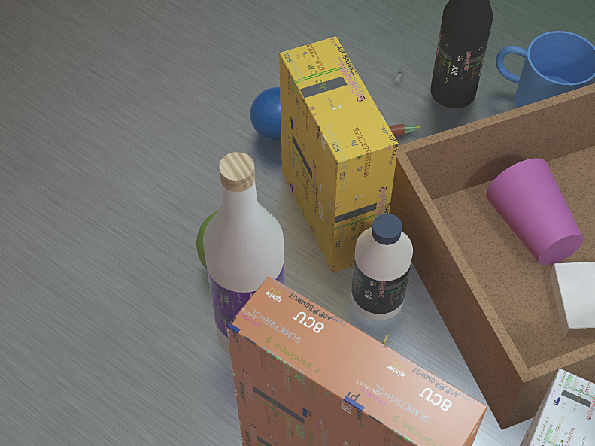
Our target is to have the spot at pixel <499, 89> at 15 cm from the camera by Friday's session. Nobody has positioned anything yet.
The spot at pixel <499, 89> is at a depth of 128 cm.
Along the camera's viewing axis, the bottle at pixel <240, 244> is 89 cm out.
